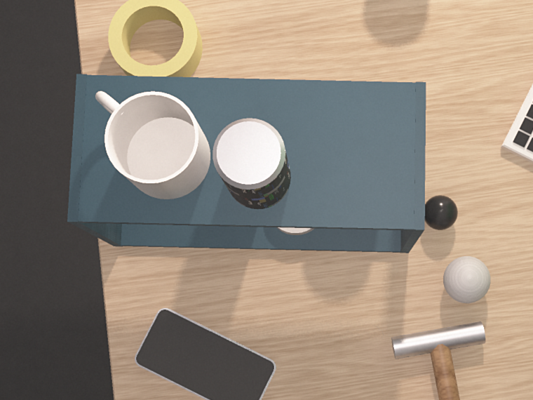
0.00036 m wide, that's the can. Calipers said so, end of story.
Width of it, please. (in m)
0.00036 m can't be right. It looks like about 0.063 m.
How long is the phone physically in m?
Roughly 0.16 m
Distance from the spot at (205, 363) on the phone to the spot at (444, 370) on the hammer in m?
Roughly 0.287 m
